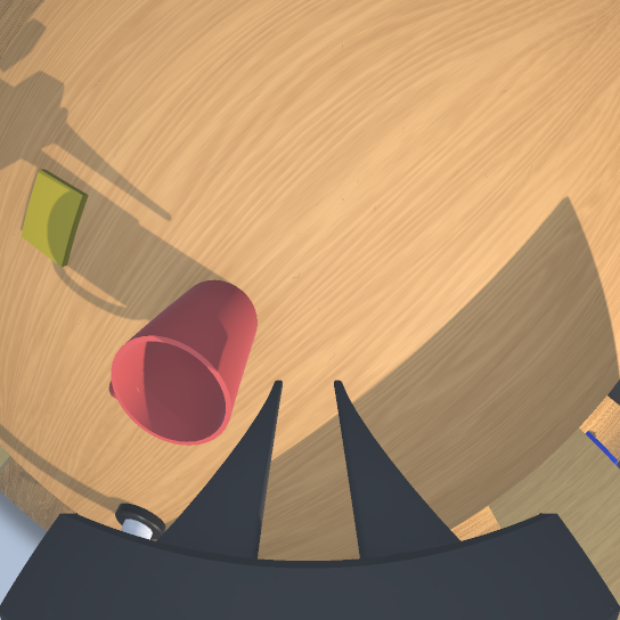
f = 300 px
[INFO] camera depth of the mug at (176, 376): 20.5 centimetres.
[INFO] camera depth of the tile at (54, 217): 20 centimetres.
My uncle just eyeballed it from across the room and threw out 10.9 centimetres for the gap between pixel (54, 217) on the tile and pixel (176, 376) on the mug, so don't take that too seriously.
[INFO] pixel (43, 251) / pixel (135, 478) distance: 31.7 centimetres.
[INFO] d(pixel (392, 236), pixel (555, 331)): 24.6 centimetres.
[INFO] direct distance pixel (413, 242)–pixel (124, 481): 48.2 centimetres.
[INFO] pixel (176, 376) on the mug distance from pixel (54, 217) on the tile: 19.9 centimetres.
